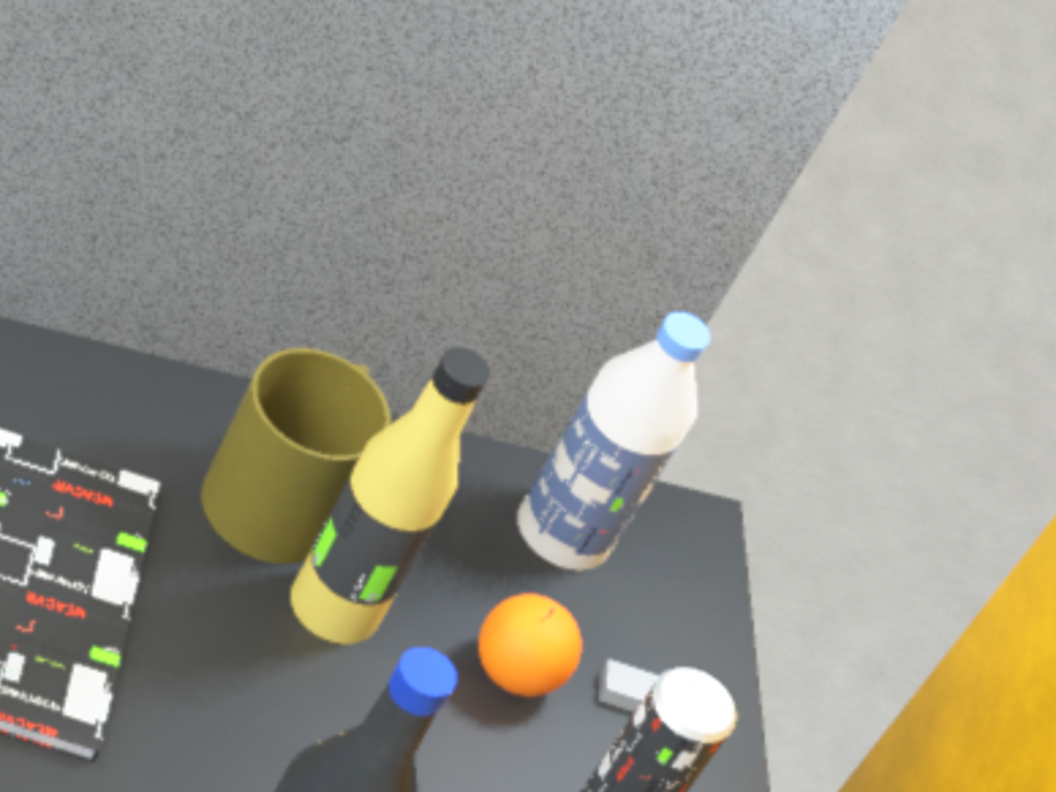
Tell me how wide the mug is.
8 centimetres.
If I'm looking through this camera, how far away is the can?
185 centimetres.
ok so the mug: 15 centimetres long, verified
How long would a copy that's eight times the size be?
120 centimetres.
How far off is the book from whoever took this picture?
206 centimetres.
